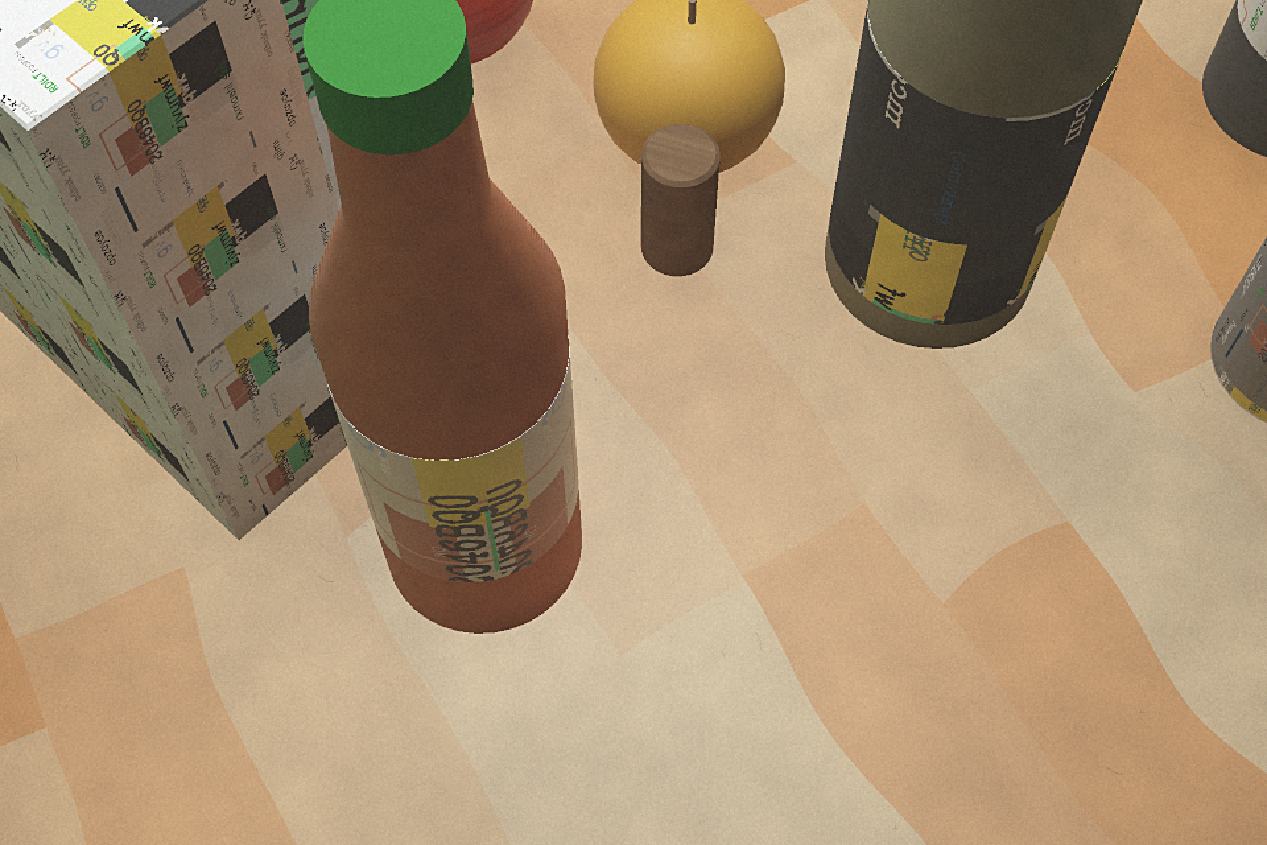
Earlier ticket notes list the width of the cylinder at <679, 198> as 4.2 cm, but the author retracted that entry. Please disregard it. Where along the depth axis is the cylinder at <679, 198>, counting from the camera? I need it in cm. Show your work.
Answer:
Actual size ≈ 2.3 cm
Opposite edges: (642, 200), (715, 200)
Size in the image = 715 − 642 = 73 px
Focal length ≈ 1670 px
Depth = focal length × actual size / size in the image = 1670 × 2.3 / 73 = 52.6 cm
